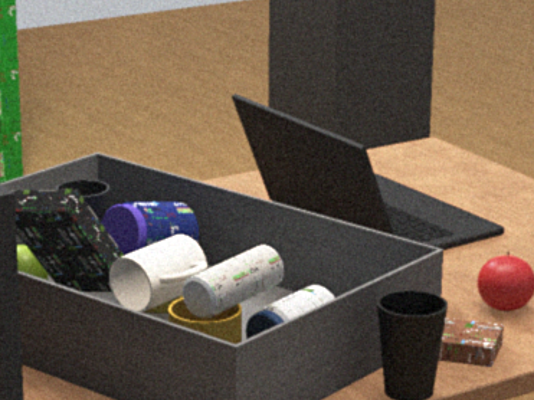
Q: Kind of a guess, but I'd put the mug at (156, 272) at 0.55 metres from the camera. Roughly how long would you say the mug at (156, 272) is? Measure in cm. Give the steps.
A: Distance from the camera: about 236.2 cm
Endpoints: (112, 292), (203, 256)
Size in pixels = sqrt((203 - 112)^2 + (292 - 256)^2) = 98 px
Focal length: about 1880 px
Physical size = distance from the camera * size in pixels / focal length = 236.2 * 98 / 1880 = 12.3 cm
